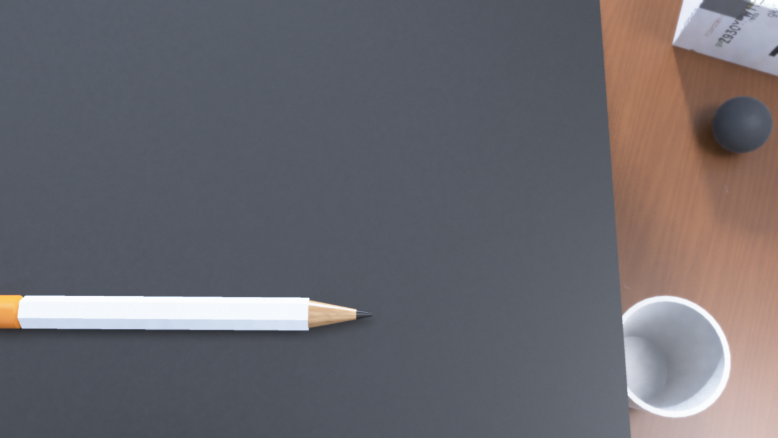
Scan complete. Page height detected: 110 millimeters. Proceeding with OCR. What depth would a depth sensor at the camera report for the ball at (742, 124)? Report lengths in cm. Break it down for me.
Actual size ~ 3.9 cm
Edges: (721, 145), (763, 103)
Size in the image = sqrt((763 - 721)**2 + (145 - 103)**2) = 59 px
Focal length ~ 910 px
Depth = focal length * actual size / size in the image = 910 * 3.9 / 59 = 60.2 cm
